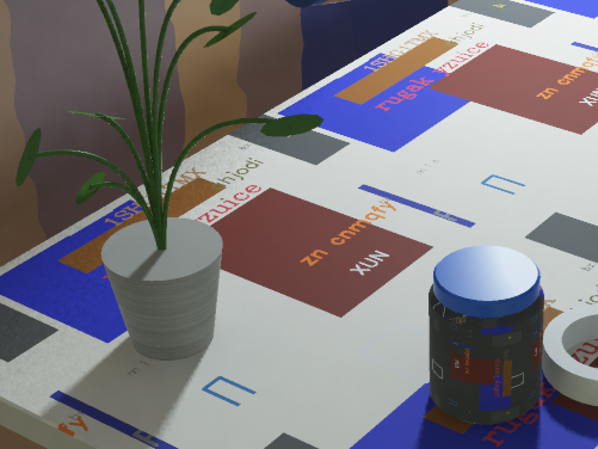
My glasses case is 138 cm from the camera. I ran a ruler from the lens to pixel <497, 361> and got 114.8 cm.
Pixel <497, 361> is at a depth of 114.8 cm.
